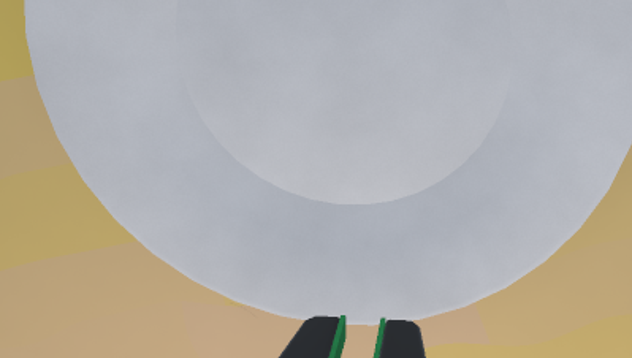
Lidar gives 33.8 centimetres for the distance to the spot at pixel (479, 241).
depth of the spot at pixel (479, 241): 33.8 centimetres.
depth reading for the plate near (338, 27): 32.1 centimetres.
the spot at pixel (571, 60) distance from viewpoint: 29.5 centimetres.
